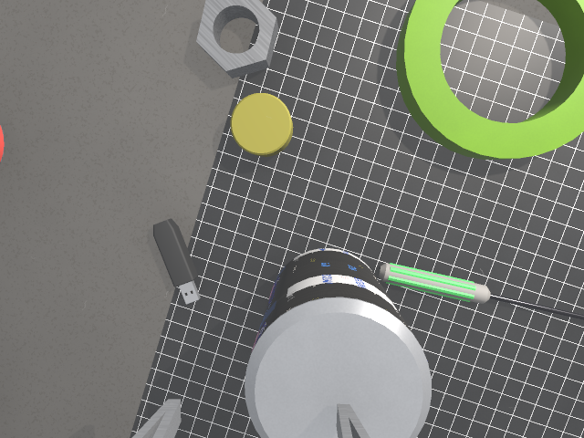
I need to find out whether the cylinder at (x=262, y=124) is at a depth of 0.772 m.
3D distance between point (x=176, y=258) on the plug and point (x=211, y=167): 0.057 m.
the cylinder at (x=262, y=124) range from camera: 0.254 m.
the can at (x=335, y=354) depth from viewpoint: 0.165 m.
